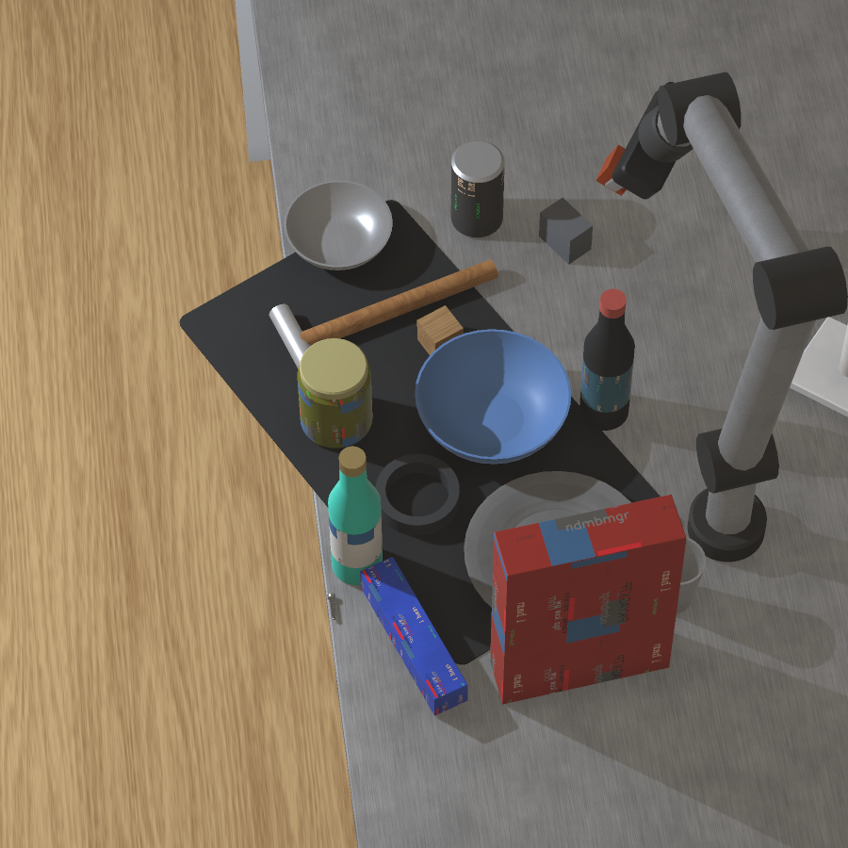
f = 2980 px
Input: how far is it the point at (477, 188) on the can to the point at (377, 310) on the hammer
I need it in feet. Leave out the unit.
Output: 0.6
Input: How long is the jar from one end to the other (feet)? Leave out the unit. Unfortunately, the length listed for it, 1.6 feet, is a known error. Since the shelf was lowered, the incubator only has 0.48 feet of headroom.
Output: 0.4
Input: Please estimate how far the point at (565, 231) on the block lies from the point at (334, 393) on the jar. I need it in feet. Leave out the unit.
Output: 1.3
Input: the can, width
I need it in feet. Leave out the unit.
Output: 0.2
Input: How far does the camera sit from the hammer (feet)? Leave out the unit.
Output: 12
